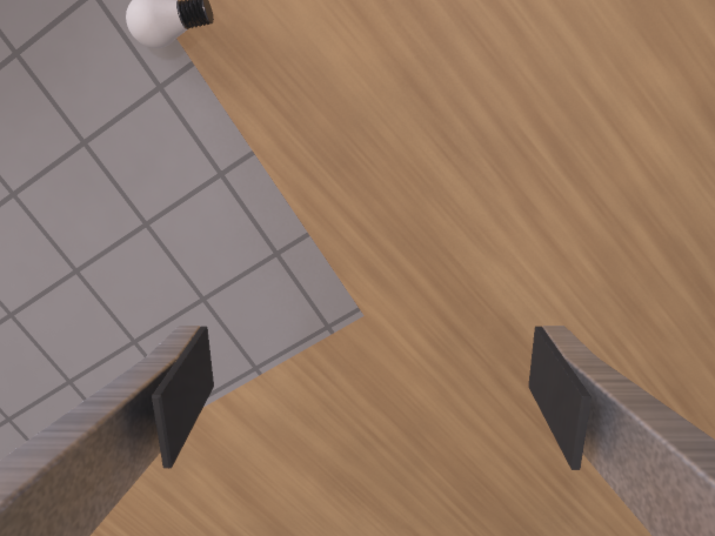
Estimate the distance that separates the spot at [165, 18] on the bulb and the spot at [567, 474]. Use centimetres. Straight line: 31.9cm.
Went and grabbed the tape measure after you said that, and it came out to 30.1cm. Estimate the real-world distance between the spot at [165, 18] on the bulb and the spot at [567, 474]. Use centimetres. I get 30.1cm.
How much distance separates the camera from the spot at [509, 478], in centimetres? It's 29.7cm away.
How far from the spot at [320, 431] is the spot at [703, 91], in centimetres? It comes to 24.8cm.
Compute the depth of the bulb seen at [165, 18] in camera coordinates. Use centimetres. Depth: 21.4cm.
